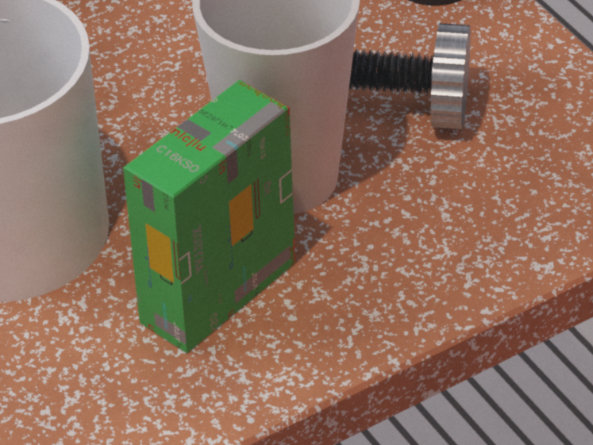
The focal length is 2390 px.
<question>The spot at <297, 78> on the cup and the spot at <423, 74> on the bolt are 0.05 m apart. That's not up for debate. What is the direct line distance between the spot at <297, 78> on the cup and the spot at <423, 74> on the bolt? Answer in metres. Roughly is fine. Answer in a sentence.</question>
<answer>It comes to 0.05 m.</answer>
